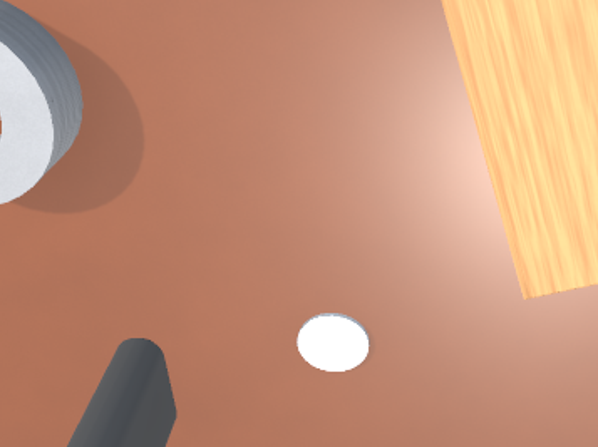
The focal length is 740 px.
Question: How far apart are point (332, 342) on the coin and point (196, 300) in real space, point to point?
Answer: 49 mm

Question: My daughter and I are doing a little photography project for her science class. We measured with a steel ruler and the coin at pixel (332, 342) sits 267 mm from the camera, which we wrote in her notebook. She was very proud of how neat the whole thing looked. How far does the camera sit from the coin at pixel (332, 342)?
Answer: 267 mm

